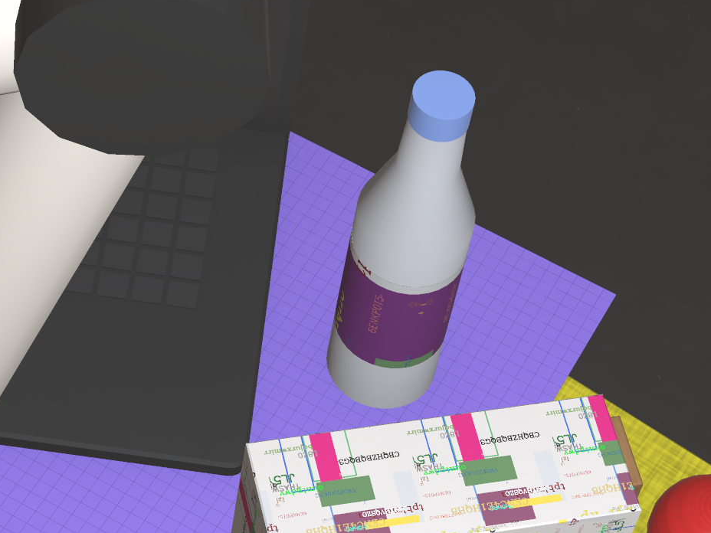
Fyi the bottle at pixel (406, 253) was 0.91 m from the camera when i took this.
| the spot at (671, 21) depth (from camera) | 1.77 m |
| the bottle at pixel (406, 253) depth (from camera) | 0.91 m |
